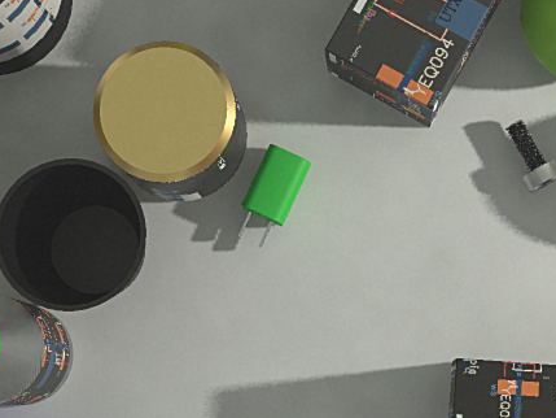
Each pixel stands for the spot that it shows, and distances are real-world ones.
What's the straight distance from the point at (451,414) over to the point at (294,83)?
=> 21.4 cm.
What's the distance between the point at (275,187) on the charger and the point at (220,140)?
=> 9 cm.
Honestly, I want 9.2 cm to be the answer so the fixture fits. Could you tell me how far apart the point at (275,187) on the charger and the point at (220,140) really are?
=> 9 cm.
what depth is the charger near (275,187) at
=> 123.4 cm.
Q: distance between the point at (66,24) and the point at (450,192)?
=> 23.8 cm.
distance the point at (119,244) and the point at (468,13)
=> 23.8 cm.
